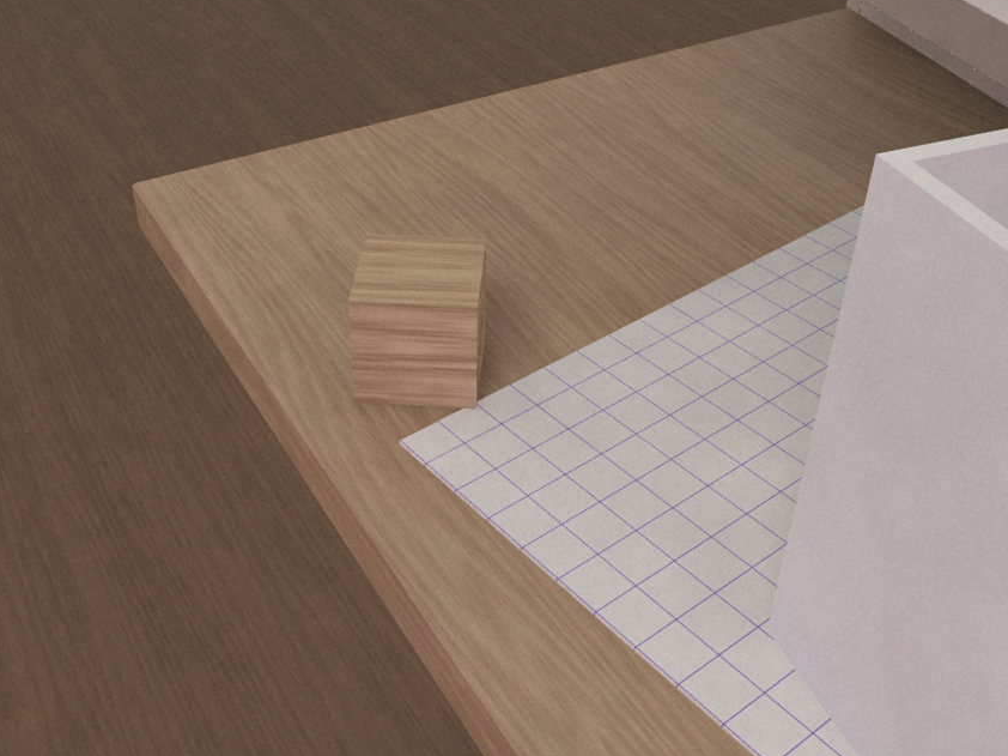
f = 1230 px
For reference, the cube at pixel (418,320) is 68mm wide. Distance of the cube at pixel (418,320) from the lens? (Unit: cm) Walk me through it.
Actual span = 6.8 cm, as given
Edge pixels: (349, 318), (484, 324)
Span in pixels = sqrt((484 - 349)^2 + (324 - 318)^2) = 135 px
Distance from the camera = focal length * actual span / span in pixels = 1230 * 6.8 / 135 = 62.0 cm
